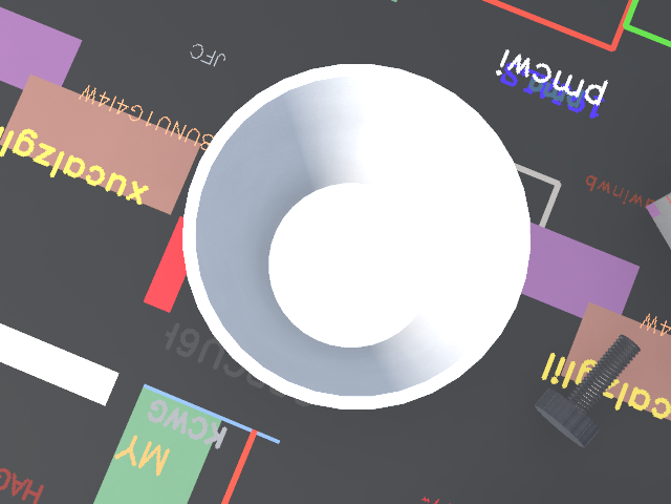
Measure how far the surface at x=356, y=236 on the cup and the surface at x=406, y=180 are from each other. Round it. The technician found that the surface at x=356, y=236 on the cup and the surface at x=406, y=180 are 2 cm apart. 2 cm
